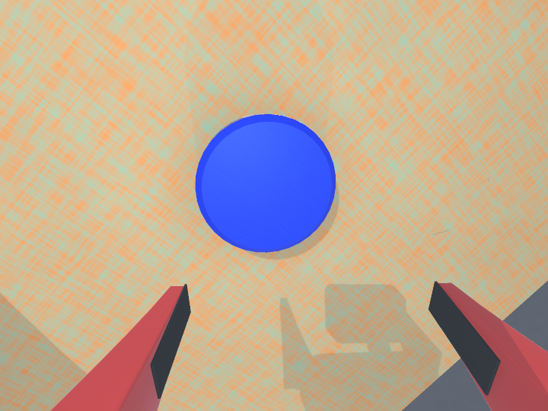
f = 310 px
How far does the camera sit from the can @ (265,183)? 180 mm
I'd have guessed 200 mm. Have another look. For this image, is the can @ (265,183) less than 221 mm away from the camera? yes
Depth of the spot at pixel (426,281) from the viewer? 260 mm
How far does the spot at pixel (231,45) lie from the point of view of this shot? 188 mm
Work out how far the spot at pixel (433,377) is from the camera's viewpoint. 293 mm
